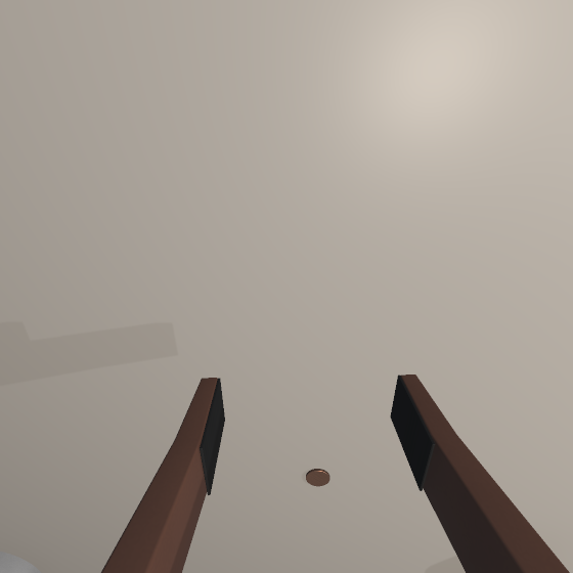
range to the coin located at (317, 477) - 24.8 cm.
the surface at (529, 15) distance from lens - 12.6 cm.
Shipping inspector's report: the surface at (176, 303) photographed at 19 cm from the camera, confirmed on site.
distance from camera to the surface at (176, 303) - 19 cm.
